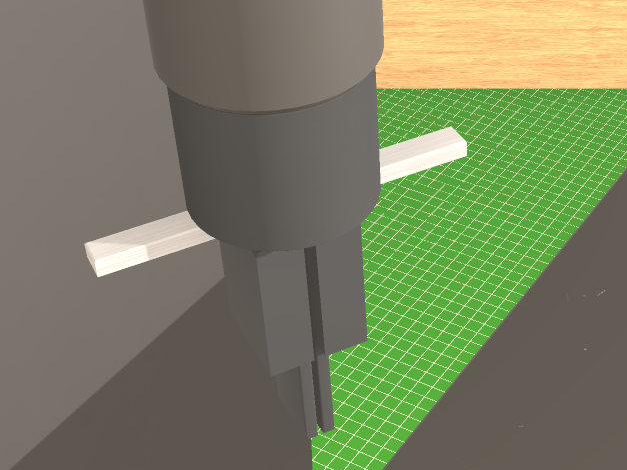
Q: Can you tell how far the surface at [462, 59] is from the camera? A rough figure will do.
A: Approx. 260 centimetres
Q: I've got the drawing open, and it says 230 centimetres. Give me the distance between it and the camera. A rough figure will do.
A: 230 centimetres
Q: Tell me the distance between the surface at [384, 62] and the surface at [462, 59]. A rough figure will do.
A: Approx. 13 centimetres
